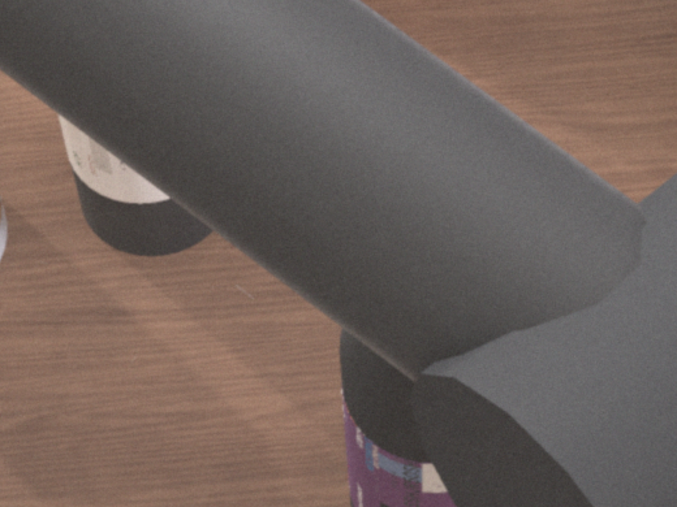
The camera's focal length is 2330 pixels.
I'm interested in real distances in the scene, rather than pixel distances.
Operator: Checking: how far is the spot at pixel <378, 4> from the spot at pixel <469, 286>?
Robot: 0.583 m.
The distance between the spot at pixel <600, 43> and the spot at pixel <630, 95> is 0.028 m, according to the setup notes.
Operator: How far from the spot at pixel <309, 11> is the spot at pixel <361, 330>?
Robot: 0.057 m.
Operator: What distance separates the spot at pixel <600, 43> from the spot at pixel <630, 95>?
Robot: 0.028 m.
